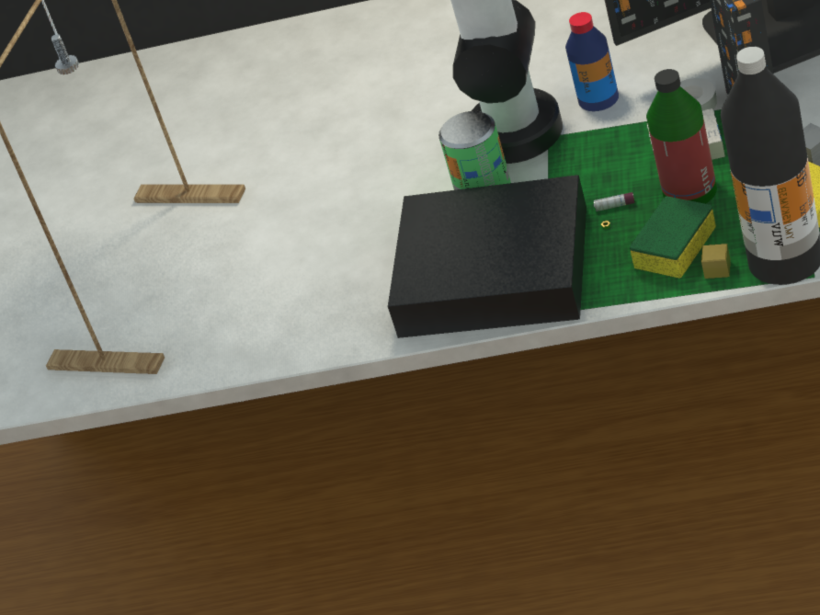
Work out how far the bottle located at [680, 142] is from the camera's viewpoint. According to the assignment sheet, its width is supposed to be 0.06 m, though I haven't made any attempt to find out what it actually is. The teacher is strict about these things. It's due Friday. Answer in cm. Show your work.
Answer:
True span ≈ 6.5 cm
Opposite edges: (652, 143), (705, 132)
Apparent span = √((705 - 652)² + (143 - 132)²) = 54 px
Focal length ≈ 2270 px
Distance from the camera = focal length × true span / apparent span = 2270 × 6.5 / 54 = 273.2 cm
